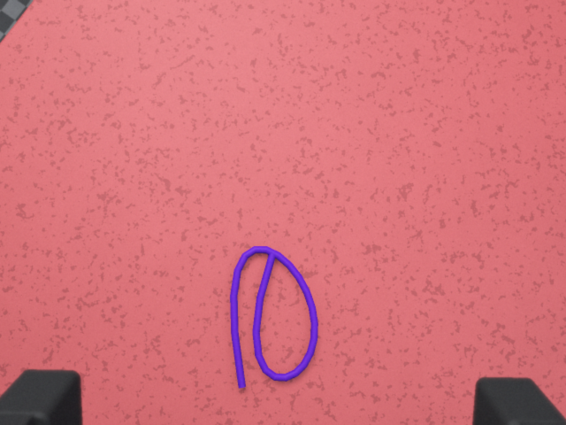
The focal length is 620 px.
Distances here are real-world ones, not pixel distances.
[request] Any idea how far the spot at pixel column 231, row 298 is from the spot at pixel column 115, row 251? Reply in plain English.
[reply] Taking depth into account, the spot at pixel column 231, row 298 and the spot at pixel column 115, row 251 are 7.4 cm apart.
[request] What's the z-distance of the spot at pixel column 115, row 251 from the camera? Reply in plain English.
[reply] The depth of the spot at pixel column 115, row 251 is 36.5 cm.
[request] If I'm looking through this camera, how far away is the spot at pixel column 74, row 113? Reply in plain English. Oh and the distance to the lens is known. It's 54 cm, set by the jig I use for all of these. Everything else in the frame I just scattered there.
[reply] The camera depth at the spot at pixel column 74, row 113 is 54 cm.
